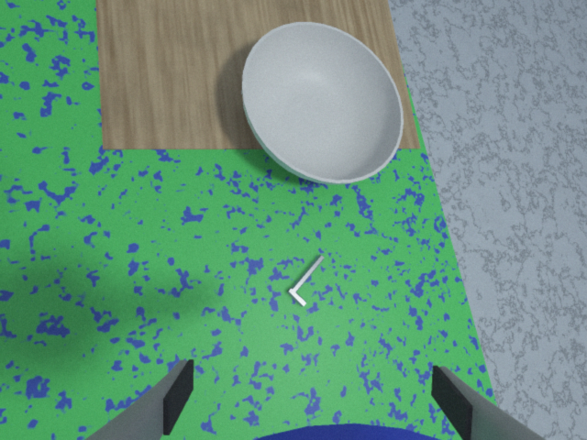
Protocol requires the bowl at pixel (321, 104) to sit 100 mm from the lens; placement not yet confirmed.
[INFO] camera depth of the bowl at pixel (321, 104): 368 mm
